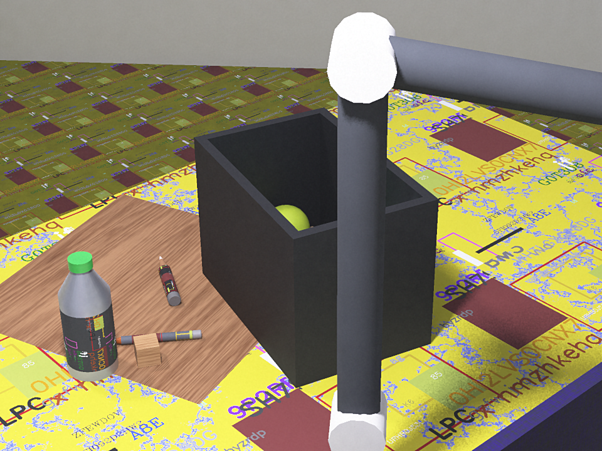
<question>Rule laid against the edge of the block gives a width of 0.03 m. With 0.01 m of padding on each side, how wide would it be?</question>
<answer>0.05 m</answer>
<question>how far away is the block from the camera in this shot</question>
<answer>1.47 m</answer>
